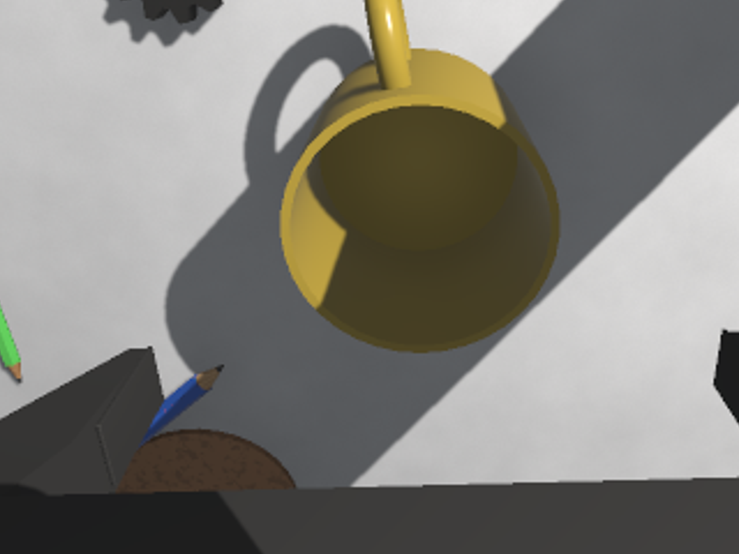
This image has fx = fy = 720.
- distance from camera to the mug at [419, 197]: 30.2 centimetres
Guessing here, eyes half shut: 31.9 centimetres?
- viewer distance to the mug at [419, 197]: 30.2 centimetres
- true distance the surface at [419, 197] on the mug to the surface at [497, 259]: 4.9 centimetres
